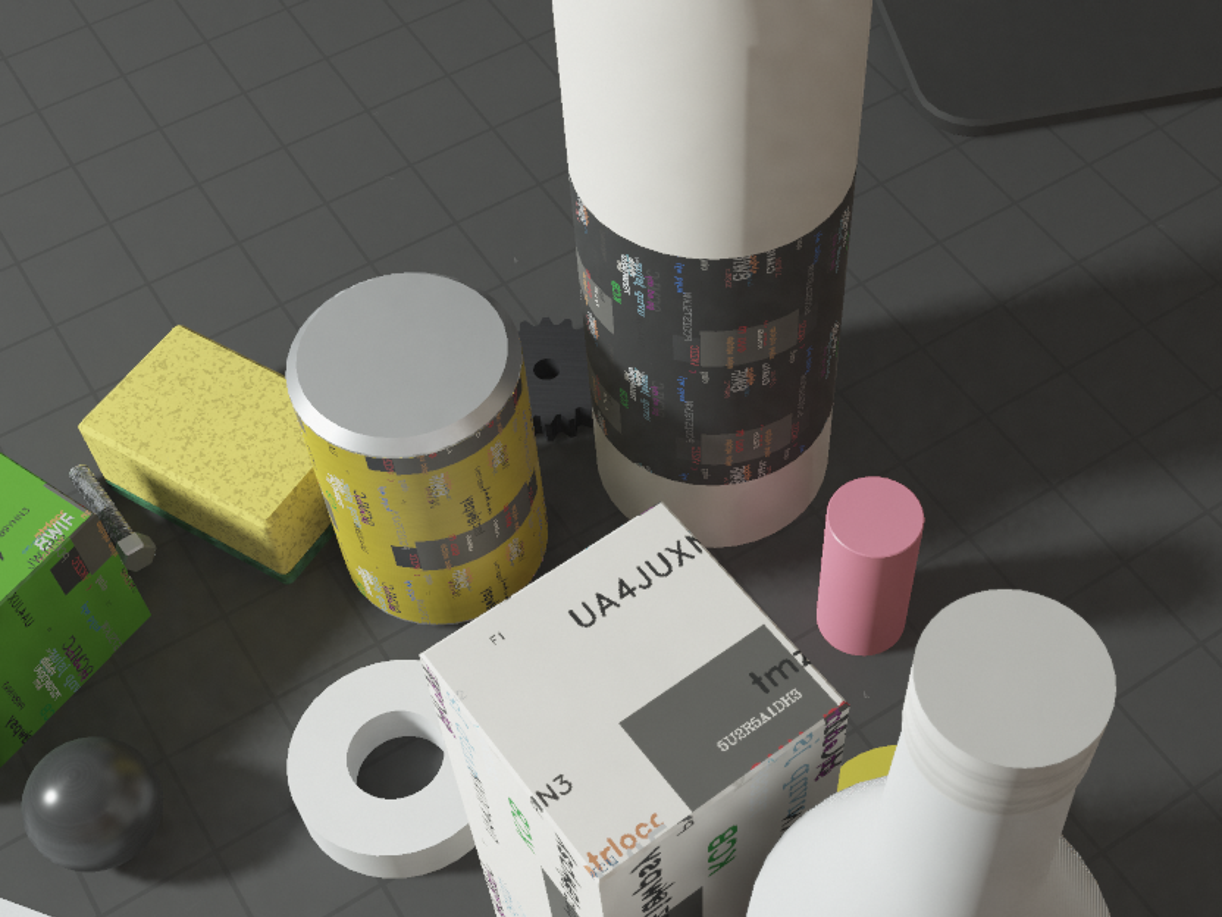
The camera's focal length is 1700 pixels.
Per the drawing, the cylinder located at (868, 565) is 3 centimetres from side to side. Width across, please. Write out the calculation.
Actual span ≈ 3.0 cm (from the question)
No estimate is needed, so the answer is 3.0 cm.
